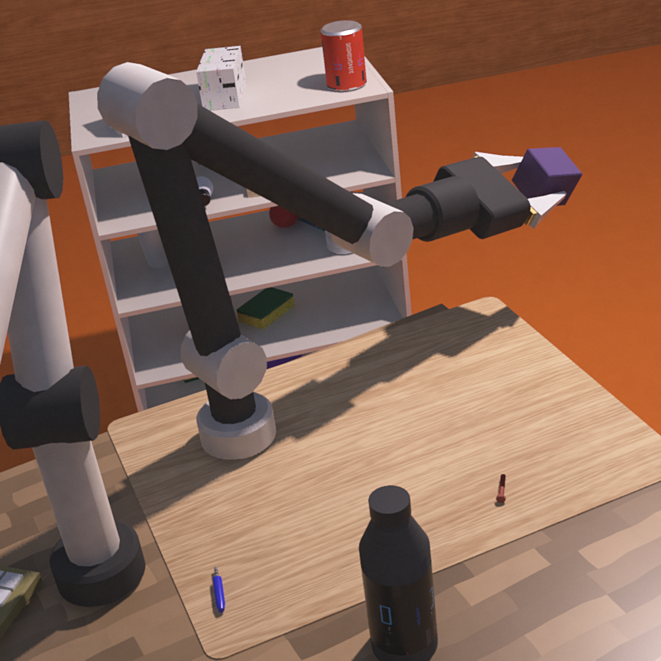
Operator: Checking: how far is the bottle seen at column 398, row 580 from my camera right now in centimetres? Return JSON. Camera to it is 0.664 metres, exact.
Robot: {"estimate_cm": 66.4}
